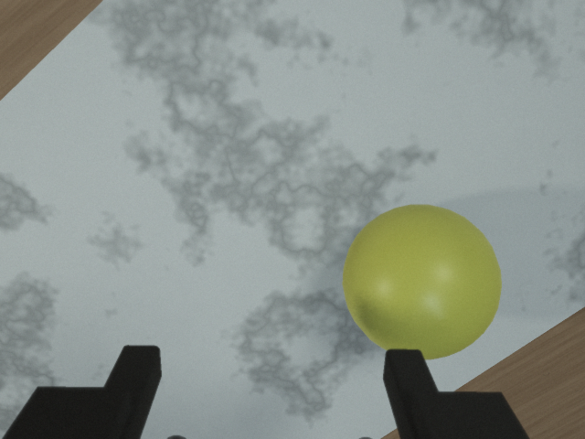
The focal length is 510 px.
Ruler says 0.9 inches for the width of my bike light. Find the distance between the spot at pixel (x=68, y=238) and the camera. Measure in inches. 8.2 inches
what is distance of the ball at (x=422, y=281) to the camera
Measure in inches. 6.4 inches
